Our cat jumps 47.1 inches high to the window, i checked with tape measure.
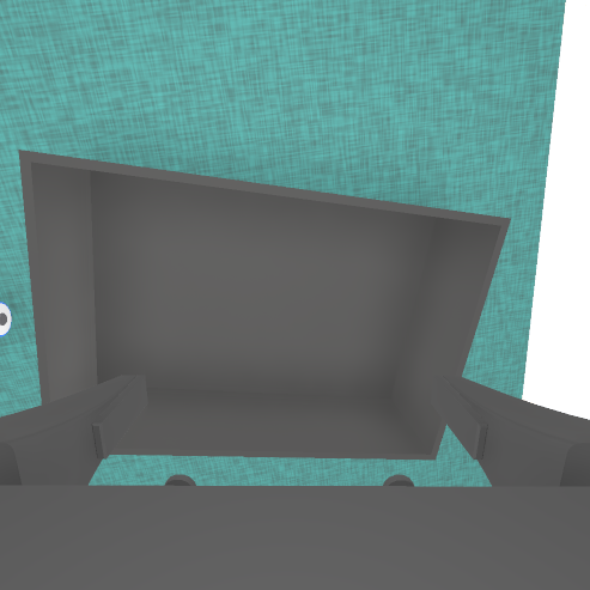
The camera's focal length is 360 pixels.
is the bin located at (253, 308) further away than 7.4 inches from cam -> Yep.
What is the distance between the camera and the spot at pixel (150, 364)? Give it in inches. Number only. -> 9.4
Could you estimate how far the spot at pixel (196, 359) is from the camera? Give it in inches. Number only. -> 9.6
